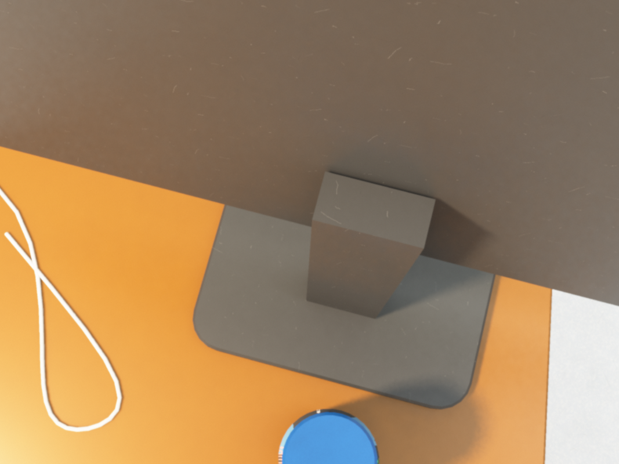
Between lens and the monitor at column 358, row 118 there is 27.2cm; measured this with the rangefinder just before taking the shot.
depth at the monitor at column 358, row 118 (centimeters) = 27.2
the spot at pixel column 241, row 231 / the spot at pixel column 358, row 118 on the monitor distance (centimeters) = 27.1
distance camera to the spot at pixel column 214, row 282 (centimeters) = 52.8
